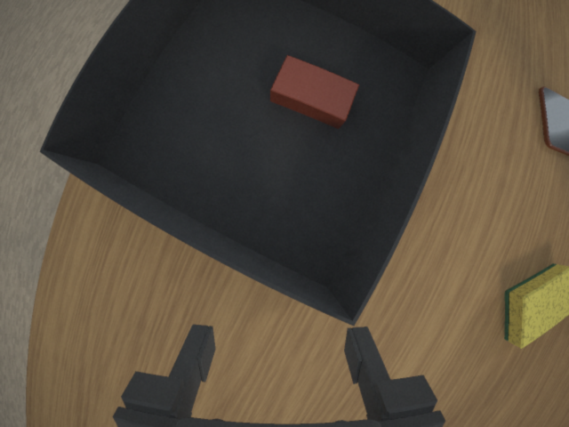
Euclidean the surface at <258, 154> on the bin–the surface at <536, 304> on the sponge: 28.2 centimeters.
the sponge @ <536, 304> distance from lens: 19.5 centimeters.
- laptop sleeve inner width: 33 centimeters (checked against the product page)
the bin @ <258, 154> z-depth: 20.6 centimeters.
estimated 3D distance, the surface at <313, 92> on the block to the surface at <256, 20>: 8.9 centimeters.
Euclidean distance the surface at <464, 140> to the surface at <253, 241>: 19.5 centimeters.
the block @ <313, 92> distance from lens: 18.5 centimeters.
